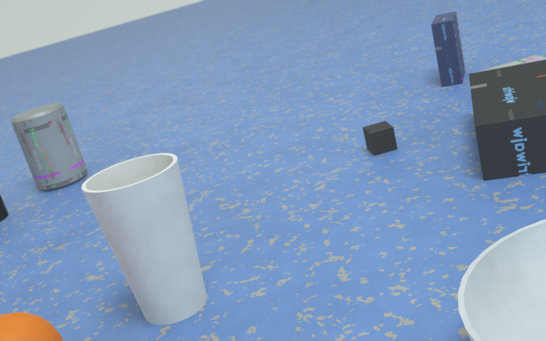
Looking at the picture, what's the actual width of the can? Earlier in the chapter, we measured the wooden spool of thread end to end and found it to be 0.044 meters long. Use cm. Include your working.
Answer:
Depth: about 90.7 cm
Edge pixels: (24, 156), (75, 138)
Size in pixels = sqrt((75 - 24)^2 + (156 - 138)^2) = 54 px
Focal length: about 650 px
True size = depth * size in pixels / focal length = 90.7 * 54 / 650 = 7.5 cm
